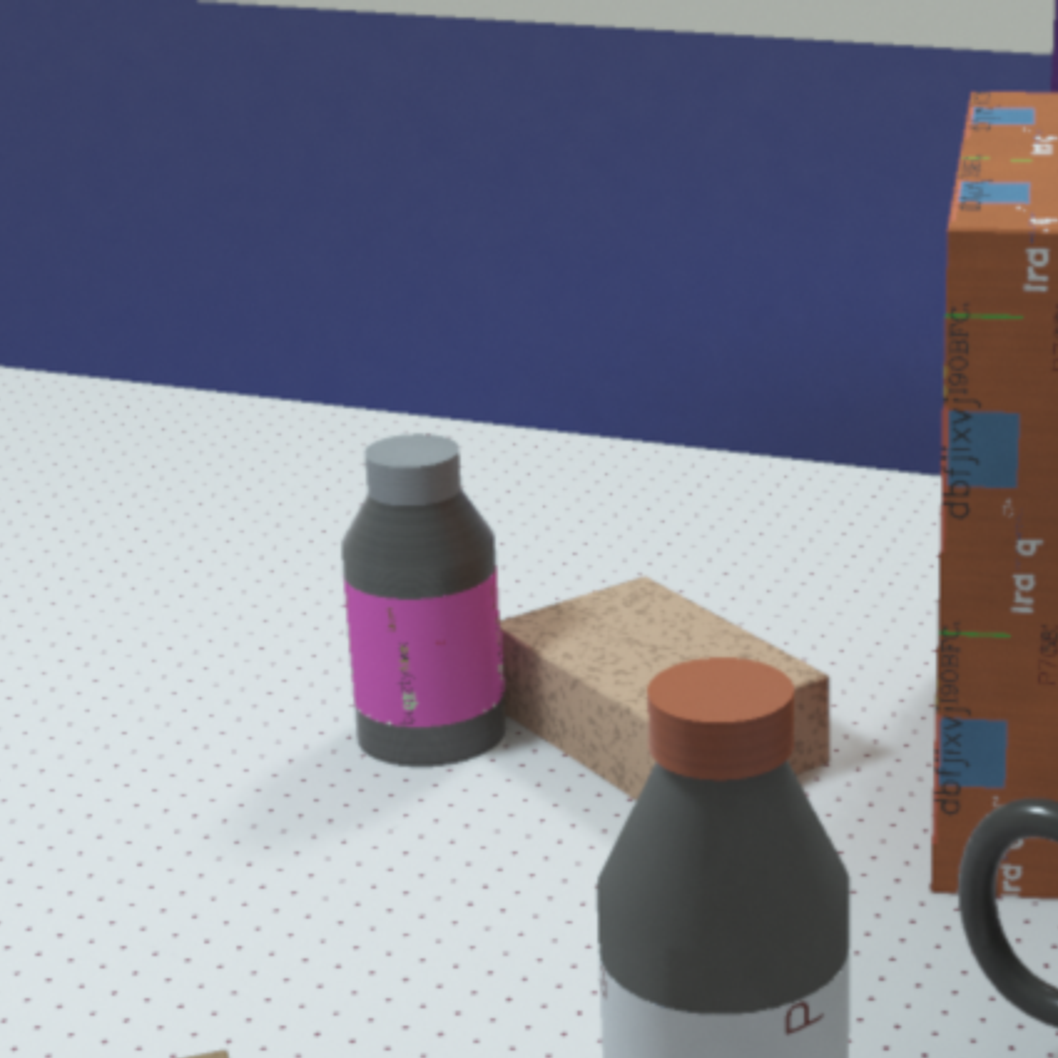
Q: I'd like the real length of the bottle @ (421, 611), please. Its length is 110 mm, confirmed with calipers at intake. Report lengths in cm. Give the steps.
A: Actual size = 11.0 cm (from the question)
Answer: 11.0 cm
